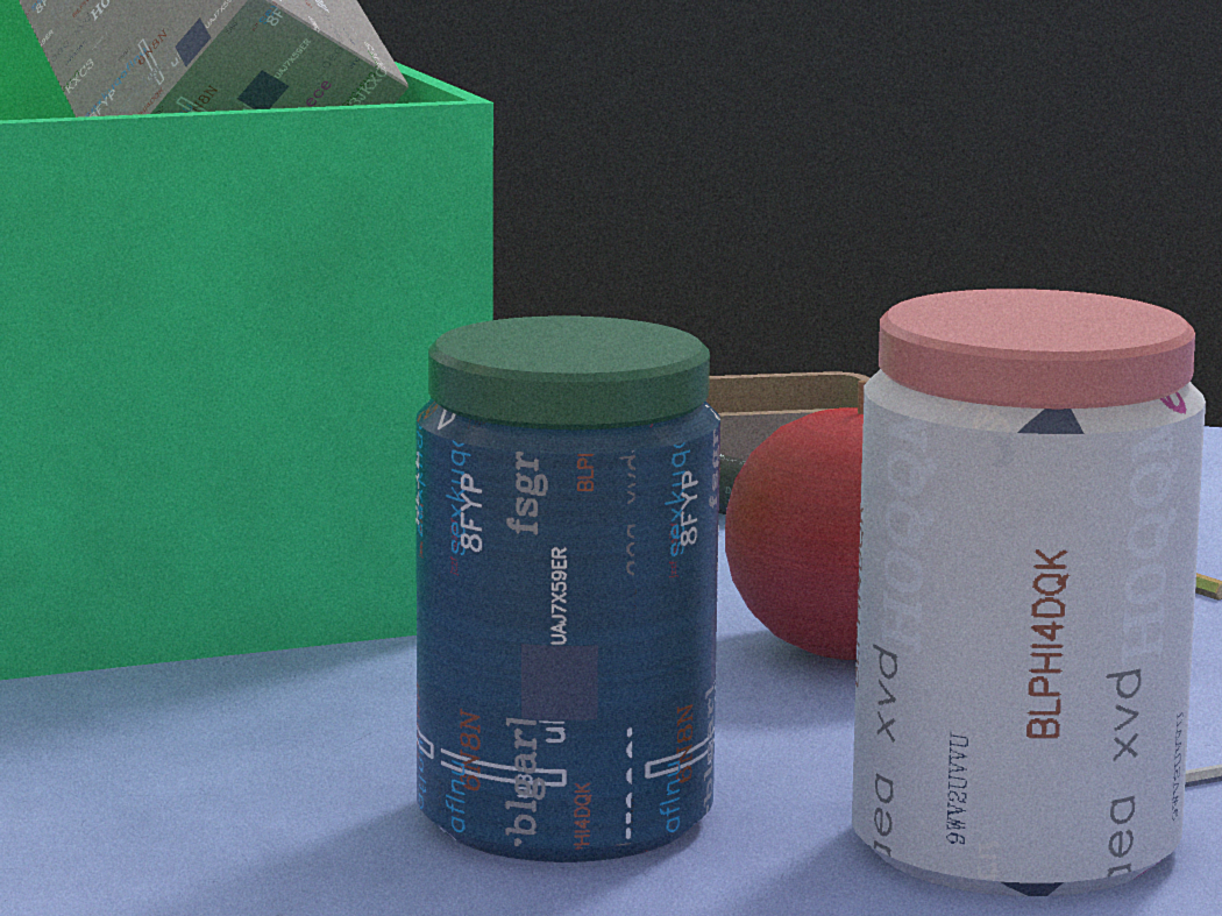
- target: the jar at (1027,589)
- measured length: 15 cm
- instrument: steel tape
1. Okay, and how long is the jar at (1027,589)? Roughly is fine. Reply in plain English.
It's 15 cm, as stated.
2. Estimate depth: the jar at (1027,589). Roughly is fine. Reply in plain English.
The camera is 83 cm from the jar at (1027,589).
